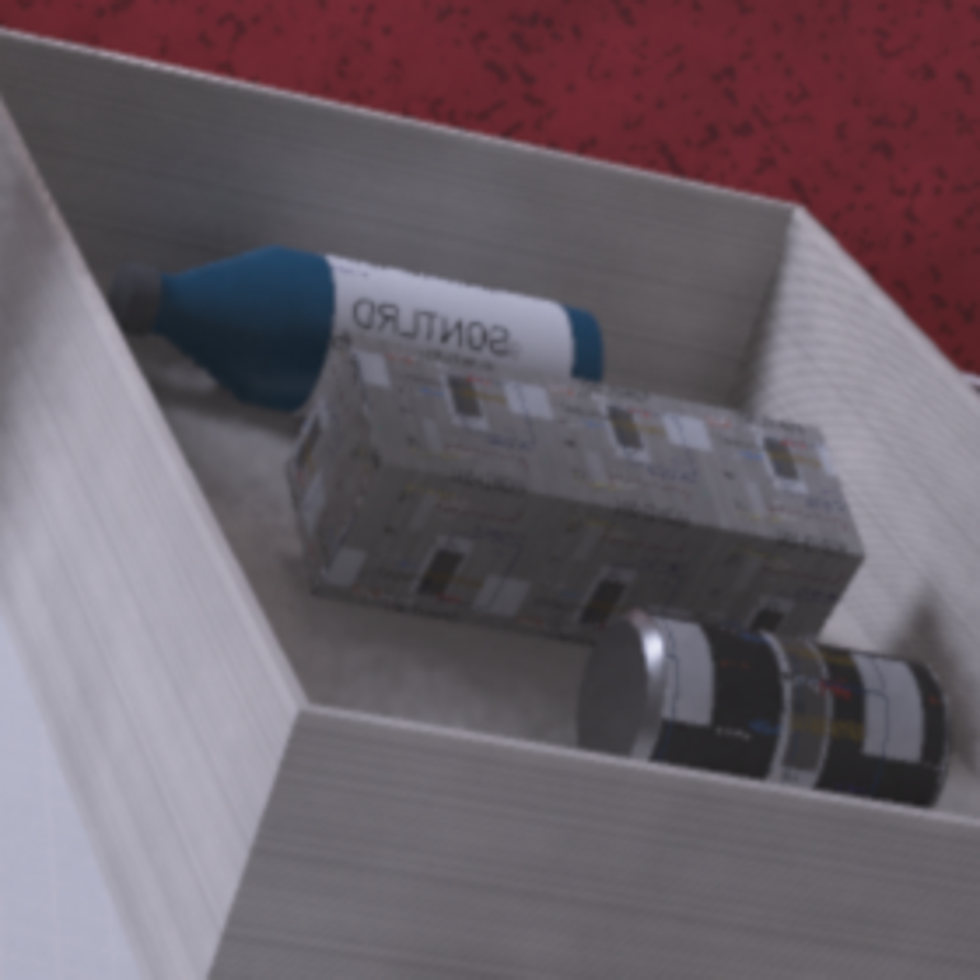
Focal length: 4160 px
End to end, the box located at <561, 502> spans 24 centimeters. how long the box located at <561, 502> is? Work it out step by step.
Physical size = 24.0 cm (your figure)
So the length is 24.0 cm.
